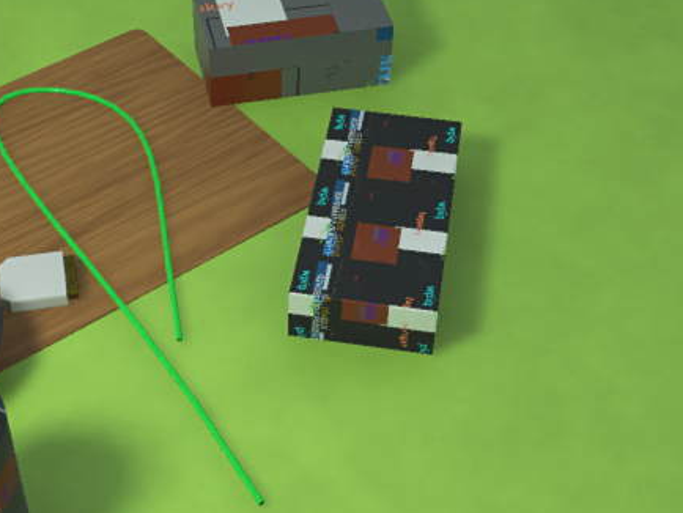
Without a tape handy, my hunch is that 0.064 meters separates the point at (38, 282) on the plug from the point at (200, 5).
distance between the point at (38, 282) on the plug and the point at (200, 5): 0.261 meters.
